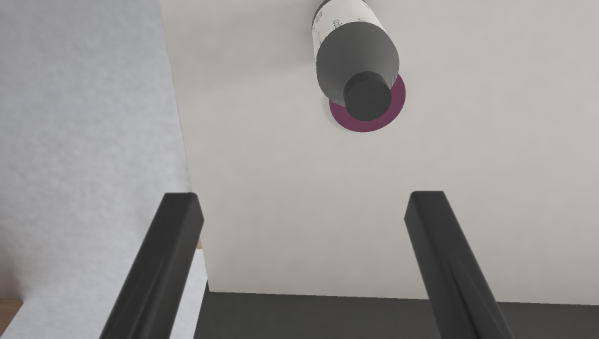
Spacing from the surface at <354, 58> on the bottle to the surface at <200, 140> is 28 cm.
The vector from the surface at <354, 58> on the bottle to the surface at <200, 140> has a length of 28 cm.
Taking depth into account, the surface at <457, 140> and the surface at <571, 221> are 28.9 cm apart.
